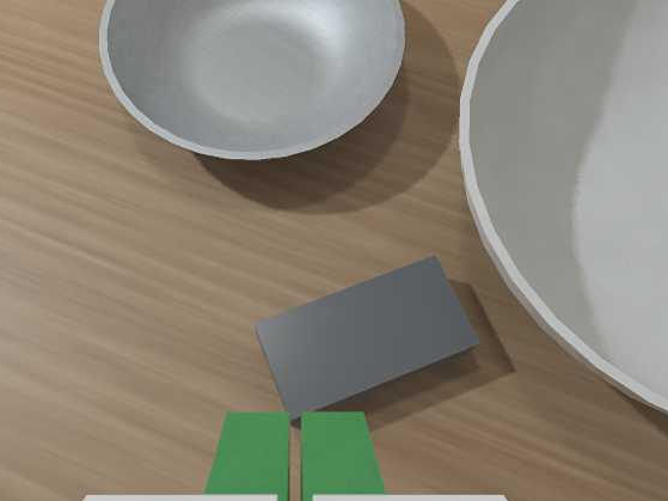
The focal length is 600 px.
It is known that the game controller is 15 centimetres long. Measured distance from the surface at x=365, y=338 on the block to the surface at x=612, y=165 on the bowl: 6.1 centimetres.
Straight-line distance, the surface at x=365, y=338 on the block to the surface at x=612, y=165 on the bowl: 6.1 centimetres.
